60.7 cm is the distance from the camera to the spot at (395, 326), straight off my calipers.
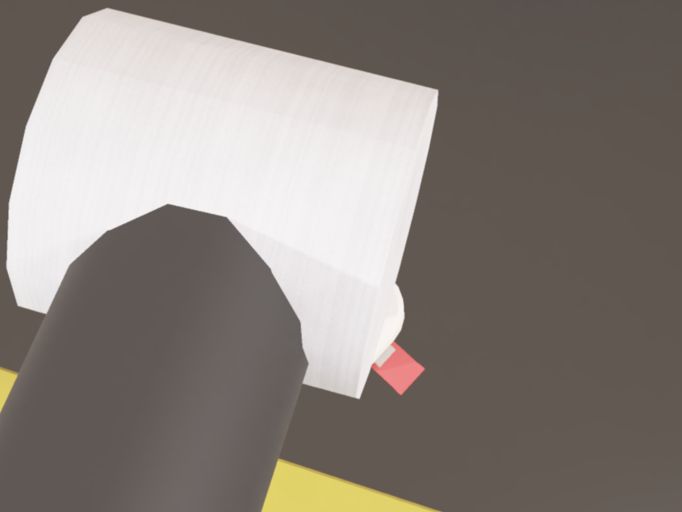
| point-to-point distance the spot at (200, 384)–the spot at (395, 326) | 23.9 cm |
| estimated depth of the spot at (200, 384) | 37.7 cm |
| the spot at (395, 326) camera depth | 60.7 cm |
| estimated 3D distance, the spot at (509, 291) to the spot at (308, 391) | 36.4 cm |
